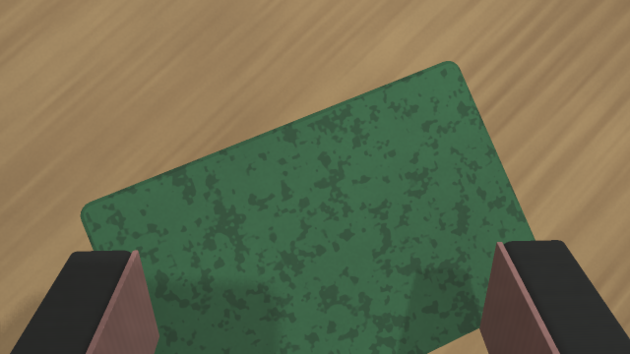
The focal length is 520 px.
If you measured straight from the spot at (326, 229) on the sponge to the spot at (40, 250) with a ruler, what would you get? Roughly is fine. Roughly 3 inches in a straight line.
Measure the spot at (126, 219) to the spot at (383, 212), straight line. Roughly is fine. Just about 2 inches.
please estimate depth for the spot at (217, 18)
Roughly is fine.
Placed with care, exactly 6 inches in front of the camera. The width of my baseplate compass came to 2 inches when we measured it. The depth is 6 inches.
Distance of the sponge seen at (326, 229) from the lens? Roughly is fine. Depth: 5 inches.
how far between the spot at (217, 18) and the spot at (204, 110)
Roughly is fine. 1 inch
